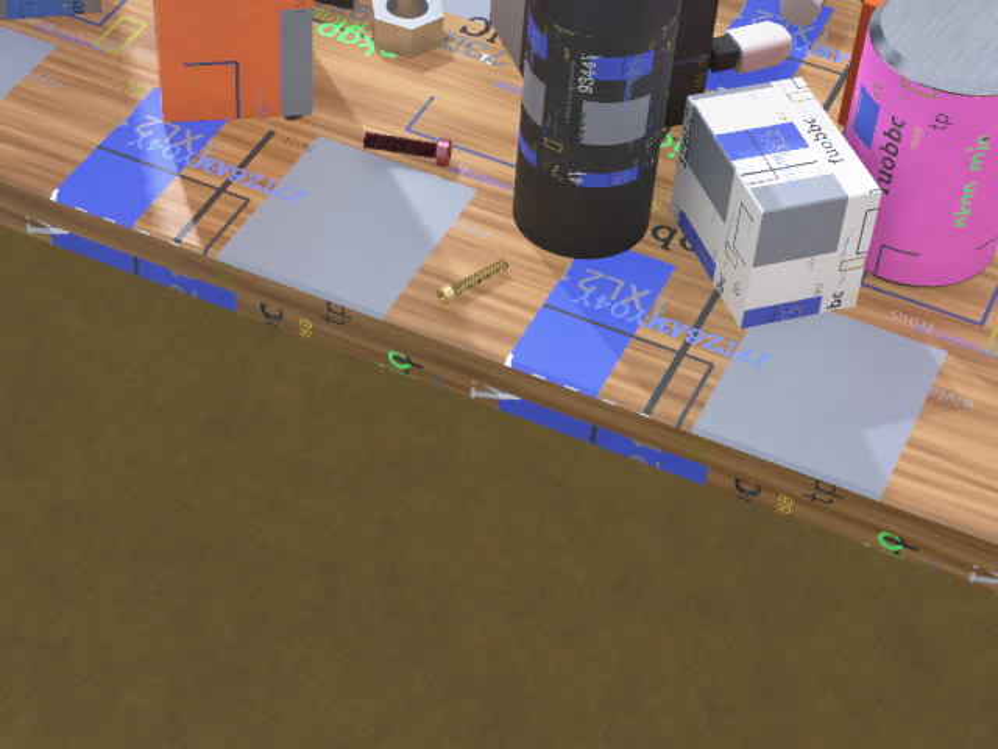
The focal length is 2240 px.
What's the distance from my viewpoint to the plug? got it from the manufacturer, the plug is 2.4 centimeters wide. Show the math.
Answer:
Physical size ≈ 2.4 cm (given)
Edges: (744, 26), (753, 69)
Apparent size = sqrt((753 - 744)^2 + (69 - 26)^2) = 44 px
Distance from the camera = focal length * physical size / apparent size = 2240 * 2.4 / 44 = 122.2 cm
